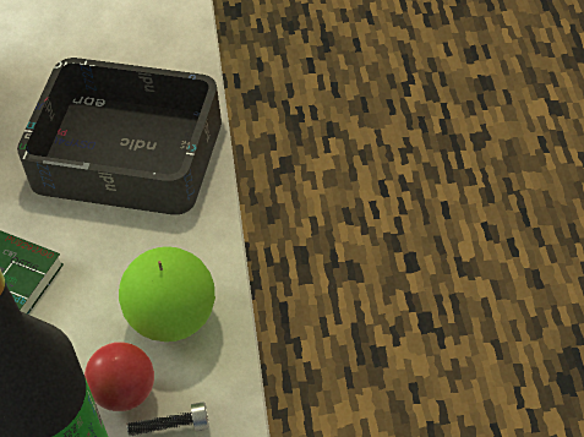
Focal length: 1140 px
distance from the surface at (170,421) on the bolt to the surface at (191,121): 33.6 cm.
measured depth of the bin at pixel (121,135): 112.5 cm.
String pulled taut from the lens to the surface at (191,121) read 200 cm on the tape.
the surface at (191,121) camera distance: 200 cm.
